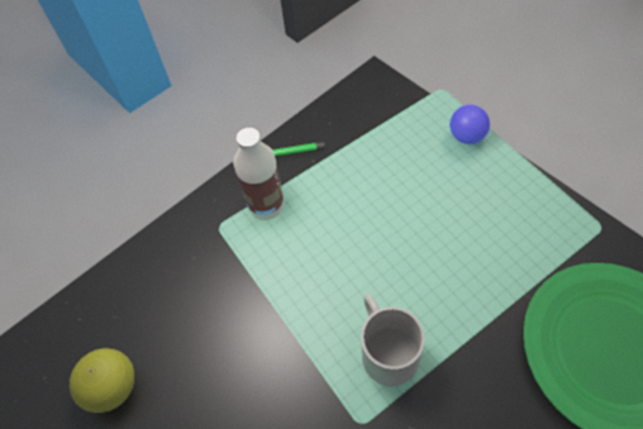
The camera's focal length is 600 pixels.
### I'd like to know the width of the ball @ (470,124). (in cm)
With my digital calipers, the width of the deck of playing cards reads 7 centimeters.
6

